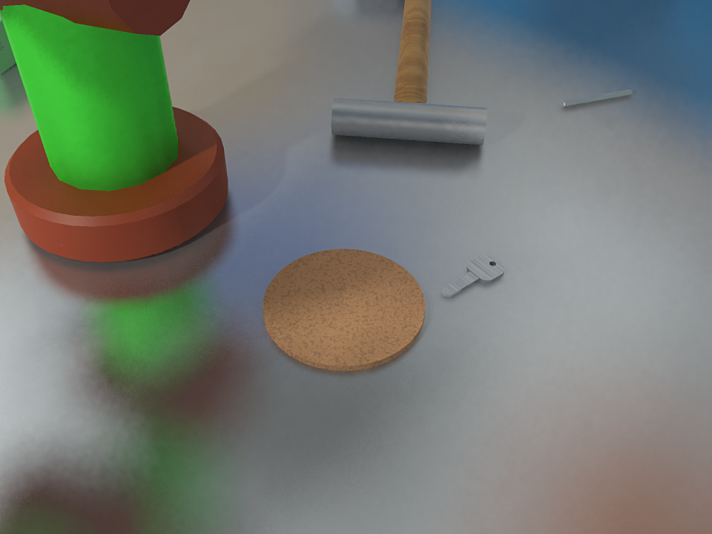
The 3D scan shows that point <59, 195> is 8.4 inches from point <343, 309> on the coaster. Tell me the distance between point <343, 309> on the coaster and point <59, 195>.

8.4 inches

